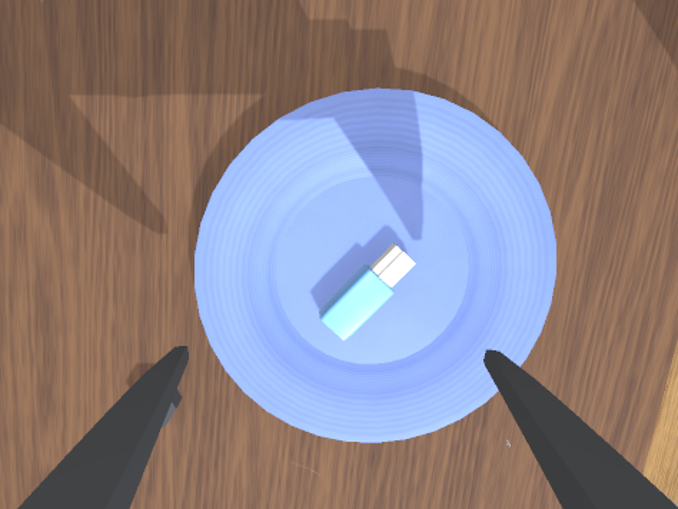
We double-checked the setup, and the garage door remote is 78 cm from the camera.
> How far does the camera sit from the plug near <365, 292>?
~17.4 cm
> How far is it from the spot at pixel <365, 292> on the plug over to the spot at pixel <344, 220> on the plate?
~3.3 cm
